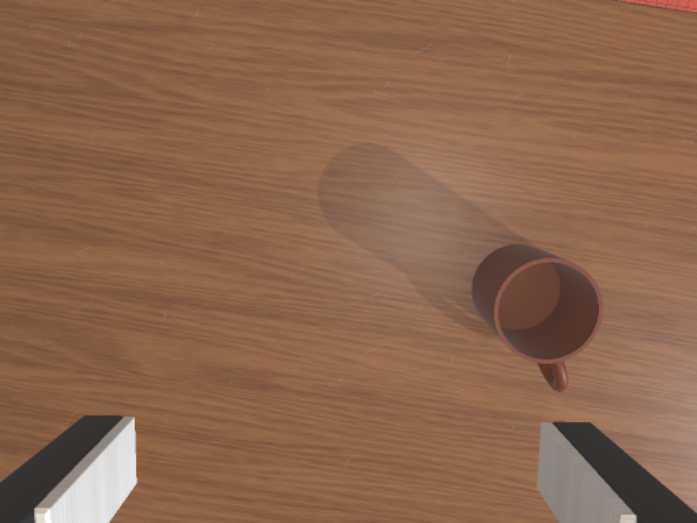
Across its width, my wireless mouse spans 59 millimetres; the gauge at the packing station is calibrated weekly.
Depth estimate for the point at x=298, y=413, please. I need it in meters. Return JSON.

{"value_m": 0.495}

